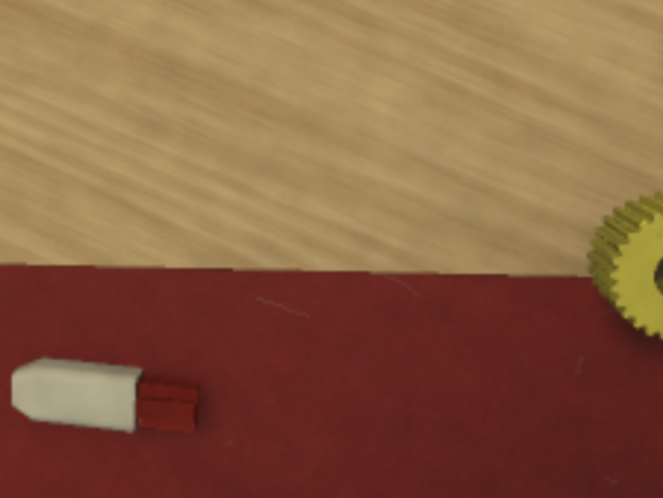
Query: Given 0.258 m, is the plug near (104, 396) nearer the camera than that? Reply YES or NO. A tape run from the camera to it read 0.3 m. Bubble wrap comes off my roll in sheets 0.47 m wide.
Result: NO.
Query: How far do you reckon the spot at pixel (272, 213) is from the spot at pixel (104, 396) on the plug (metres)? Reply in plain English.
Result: As the crow flies, the spot at pixel (104, 396) on the plug to the spot at pixel (272, 213) is 0.08 m.
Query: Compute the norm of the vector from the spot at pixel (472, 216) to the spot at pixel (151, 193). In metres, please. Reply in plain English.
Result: Measured point to point, the spot at pixel (472, 216) and the spot at pixel (151, 193) are 0.1 m apart.
